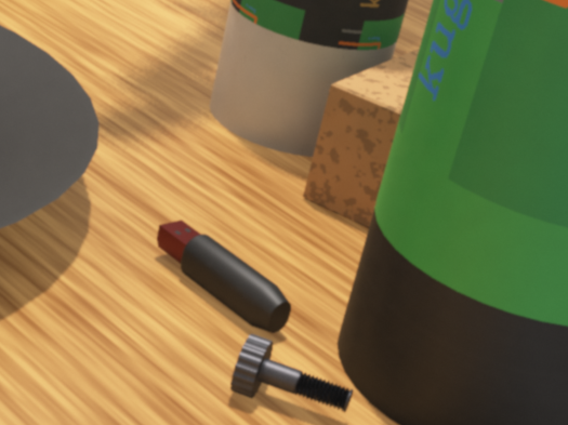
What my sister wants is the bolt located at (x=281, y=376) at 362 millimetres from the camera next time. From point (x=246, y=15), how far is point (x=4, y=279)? 144 millimetres
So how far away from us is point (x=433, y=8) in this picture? 284 millimetres
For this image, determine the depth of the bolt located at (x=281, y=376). 290 millimetres
